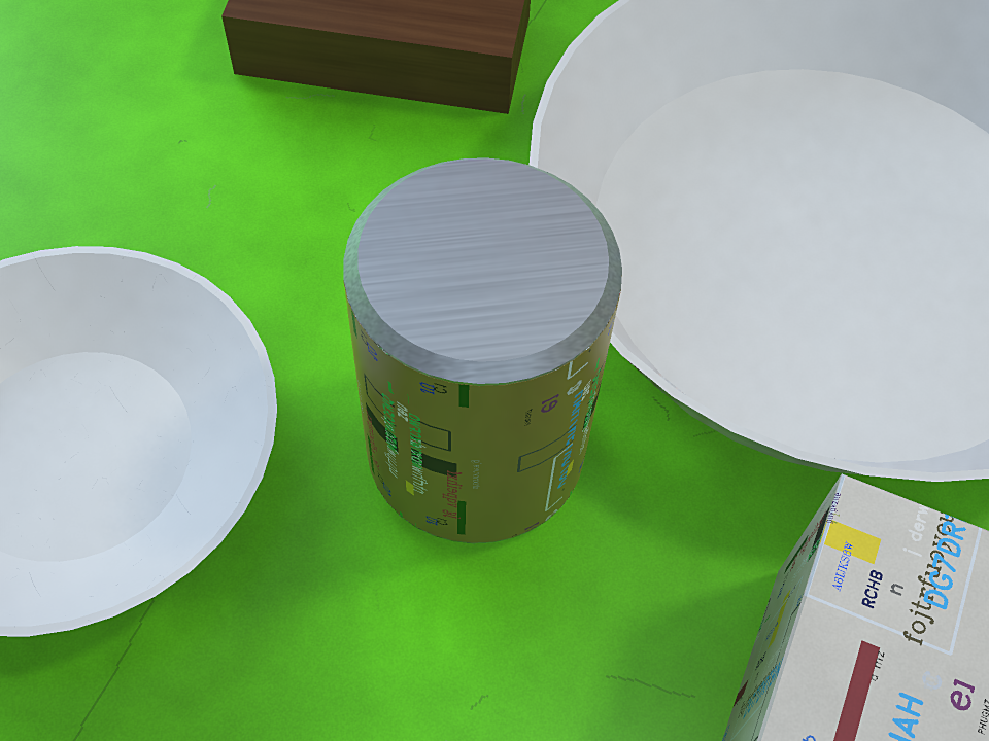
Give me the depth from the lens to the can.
Estimated at 29.2 centimeters.
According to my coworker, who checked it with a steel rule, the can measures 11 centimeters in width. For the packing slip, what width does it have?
No need to estimate: it's 11 centimeters.
